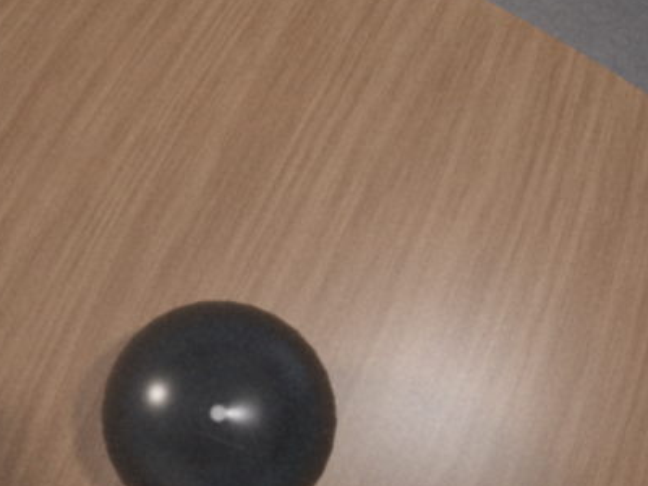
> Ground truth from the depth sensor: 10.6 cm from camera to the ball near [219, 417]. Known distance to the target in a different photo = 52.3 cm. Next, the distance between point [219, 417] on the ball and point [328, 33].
~12.9 cm
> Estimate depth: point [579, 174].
~19.1 cm
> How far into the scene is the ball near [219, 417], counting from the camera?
10.6 cm
